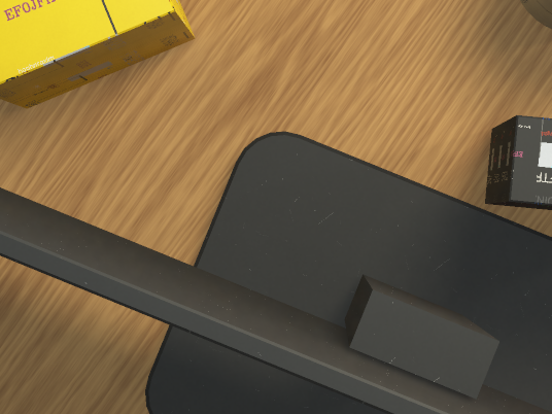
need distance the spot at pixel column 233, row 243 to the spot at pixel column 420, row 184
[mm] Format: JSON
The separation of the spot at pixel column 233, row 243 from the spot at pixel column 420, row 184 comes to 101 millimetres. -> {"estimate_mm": 101}
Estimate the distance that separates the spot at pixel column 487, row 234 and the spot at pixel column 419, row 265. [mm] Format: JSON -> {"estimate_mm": 38}
